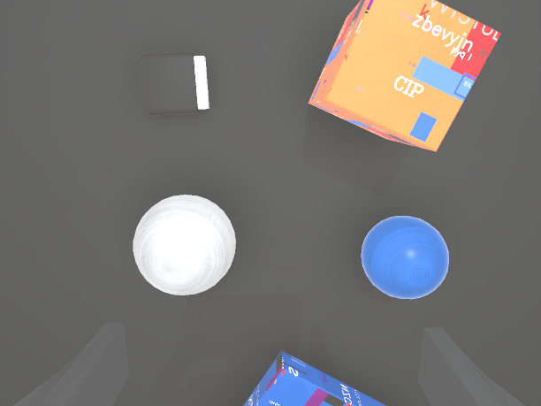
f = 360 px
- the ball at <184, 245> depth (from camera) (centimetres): 21.1
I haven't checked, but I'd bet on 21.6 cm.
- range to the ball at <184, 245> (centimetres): 21.1
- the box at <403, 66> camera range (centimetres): 17
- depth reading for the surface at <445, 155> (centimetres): 26.2
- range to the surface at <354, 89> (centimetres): 17.2
